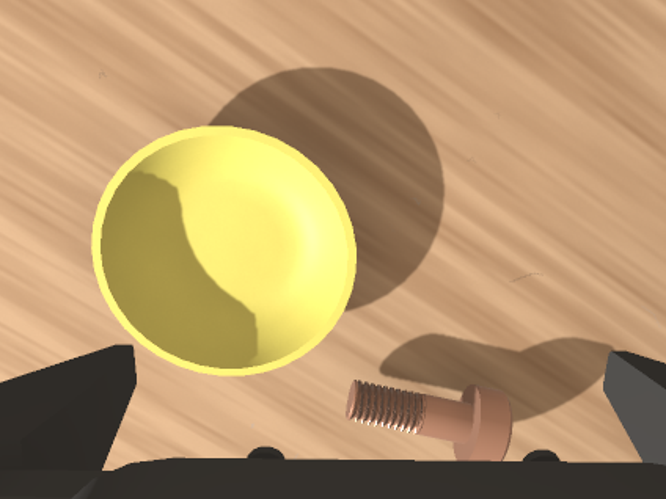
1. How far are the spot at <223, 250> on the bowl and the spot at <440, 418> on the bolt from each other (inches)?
About 4 inches
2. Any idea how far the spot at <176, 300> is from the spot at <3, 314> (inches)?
About 2.8 inches
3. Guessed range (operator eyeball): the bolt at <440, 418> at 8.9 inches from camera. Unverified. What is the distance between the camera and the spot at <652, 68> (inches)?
About 8.4 inches
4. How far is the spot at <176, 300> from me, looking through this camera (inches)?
About 9.2 inches
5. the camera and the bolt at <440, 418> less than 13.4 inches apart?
Yes
